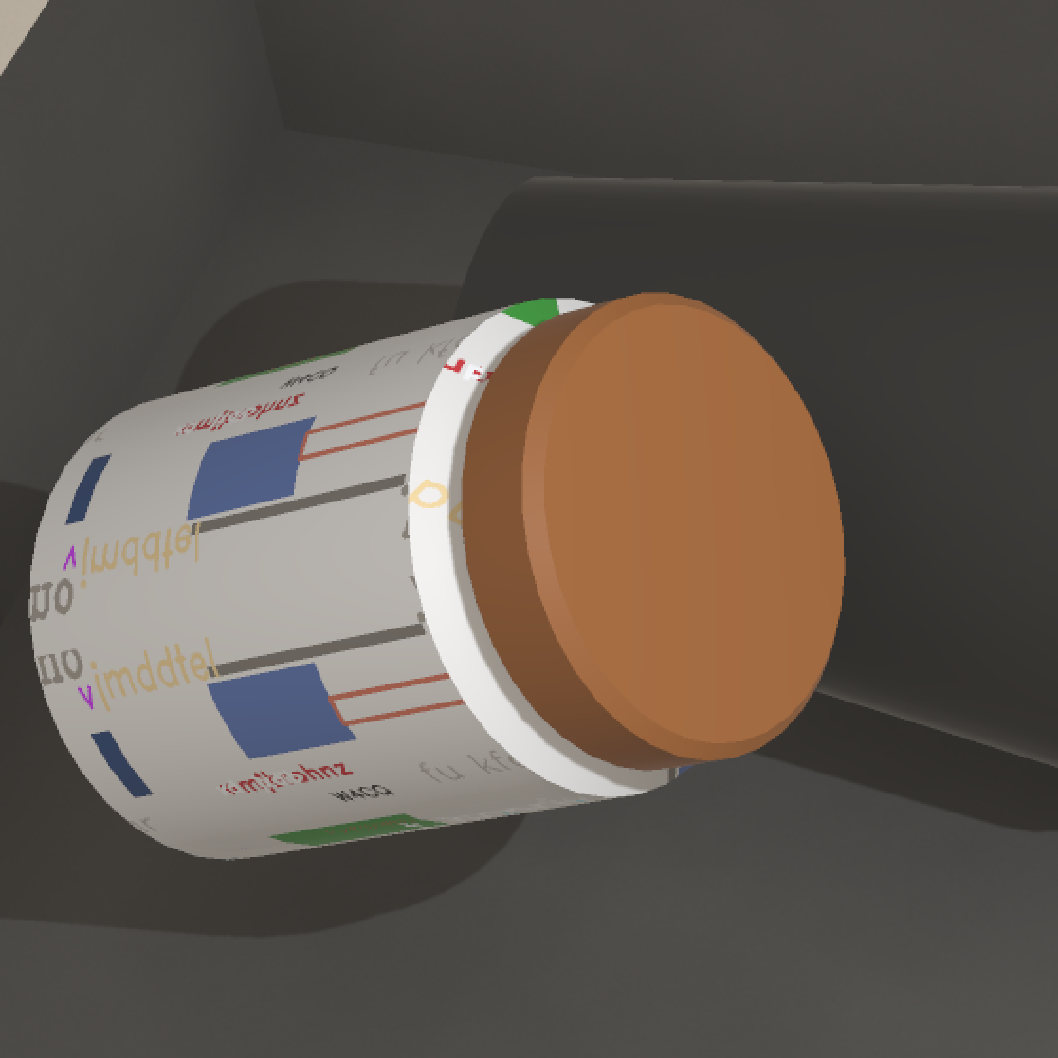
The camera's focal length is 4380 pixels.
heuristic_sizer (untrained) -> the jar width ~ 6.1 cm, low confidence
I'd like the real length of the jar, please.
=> 11.5 cm
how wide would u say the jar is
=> 6.7 cm
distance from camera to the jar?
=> 56.8 cm
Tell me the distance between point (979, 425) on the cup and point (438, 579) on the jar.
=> 9 cm
